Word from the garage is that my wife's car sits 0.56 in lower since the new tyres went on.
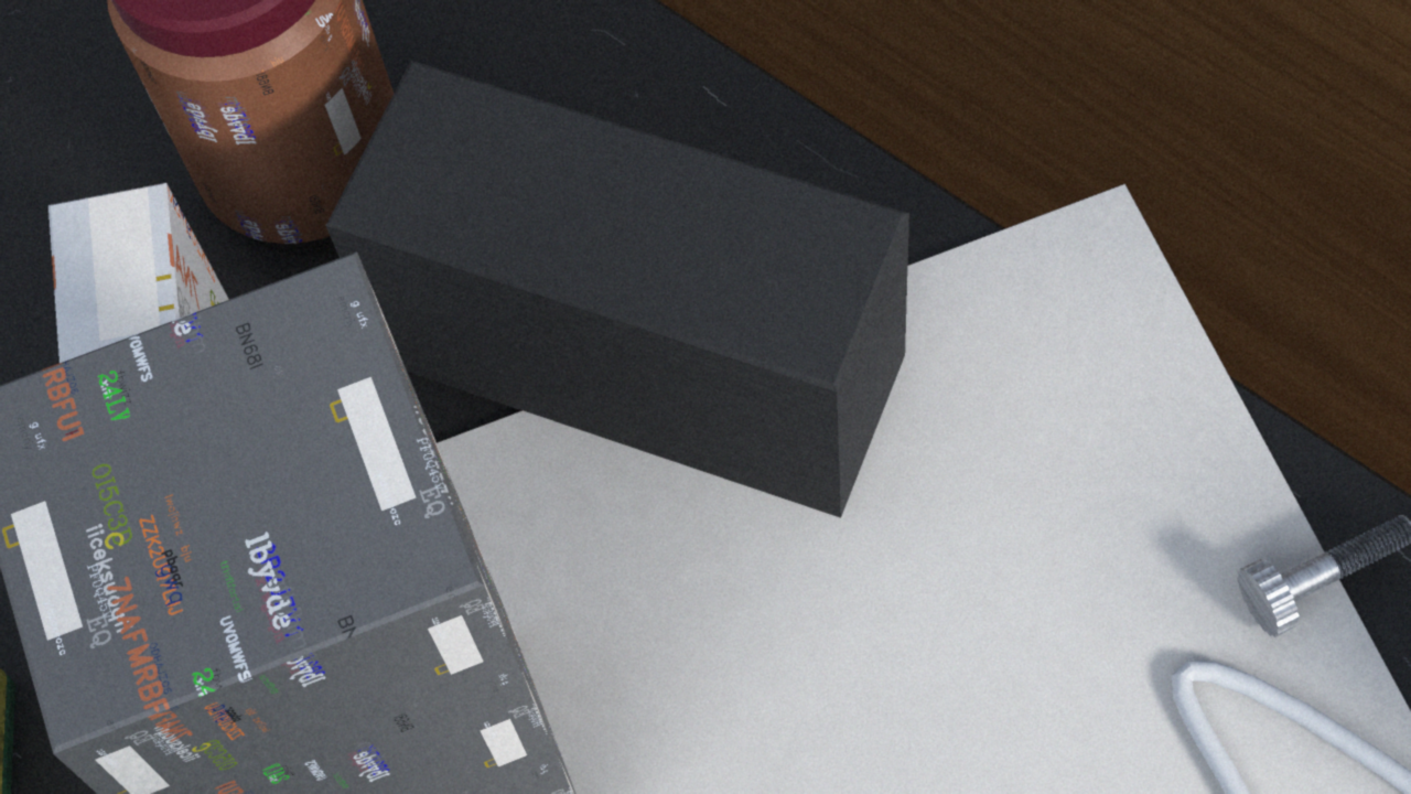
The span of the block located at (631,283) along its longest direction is 6 in.
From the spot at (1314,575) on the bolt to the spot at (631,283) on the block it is 7 in.
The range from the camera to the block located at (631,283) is 22 in.
